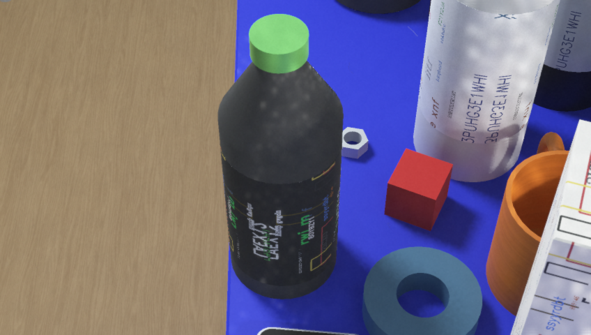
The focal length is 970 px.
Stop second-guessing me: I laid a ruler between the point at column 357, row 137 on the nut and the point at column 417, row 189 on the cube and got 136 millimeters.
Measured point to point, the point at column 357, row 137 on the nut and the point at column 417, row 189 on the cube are 136 millimeters apart.
